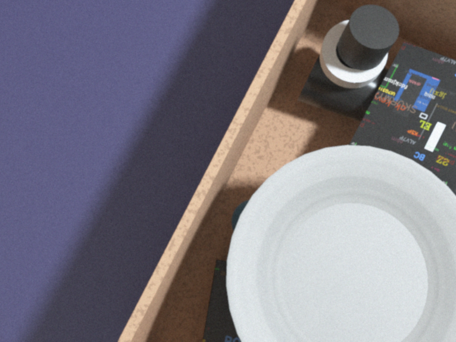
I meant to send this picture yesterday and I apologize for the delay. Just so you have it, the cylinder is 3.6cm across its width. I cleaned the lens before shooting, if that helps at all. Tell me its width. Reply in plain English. The span of the cylinder from edge to edge is 3.6cm.
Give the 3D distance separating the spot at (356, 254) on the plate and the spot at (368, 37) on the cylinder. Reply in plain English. The Euclidean distance from the spot at (356, 254) on the plate to the spot at (368, 37) on the cylinder measures 15.9cm.
